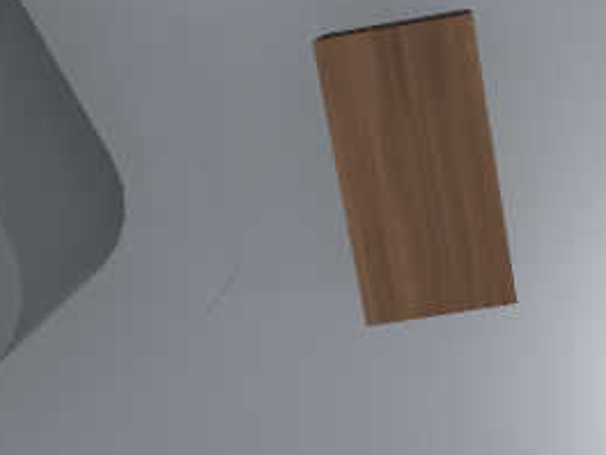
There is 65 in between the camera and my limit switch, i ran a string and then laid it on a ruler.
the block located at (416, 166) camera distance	7.2 in
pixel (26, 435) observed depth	9.1 in
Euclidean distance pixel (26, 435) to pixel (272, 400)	2.2 in
